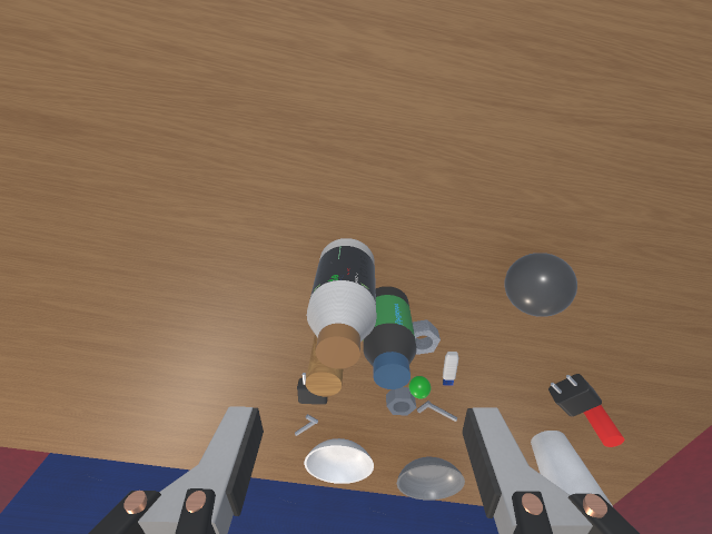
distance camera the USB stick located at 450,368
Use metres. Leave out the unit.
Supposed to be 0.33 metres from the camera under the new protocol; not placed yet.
0.39

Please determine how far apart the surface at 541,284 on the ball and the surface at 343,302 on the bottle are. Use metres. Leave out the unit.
0.16

